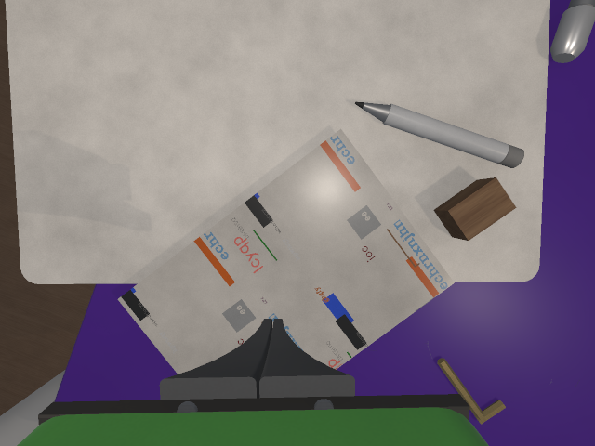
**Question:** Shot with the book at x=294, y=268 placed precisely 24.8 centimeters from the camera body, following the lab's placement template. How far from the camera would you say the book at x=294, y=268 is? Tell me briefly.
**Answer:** It's 24.8 centimeters away.

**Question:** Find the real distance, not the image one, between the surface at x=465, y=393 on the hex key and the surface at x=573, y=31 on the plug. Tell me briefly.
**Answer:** I get 28.3 centimeters.

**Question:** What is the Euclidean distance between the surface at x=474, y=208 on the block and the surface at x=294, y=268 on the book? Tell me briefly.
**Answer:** I get 13.9 centimeters.

